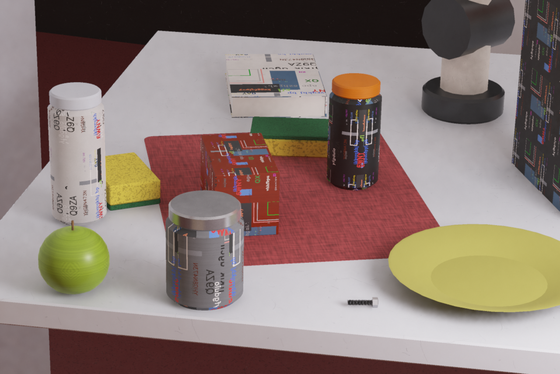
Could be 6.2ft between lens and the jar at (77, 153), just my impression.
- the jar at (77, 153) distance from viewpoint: 5.5ft
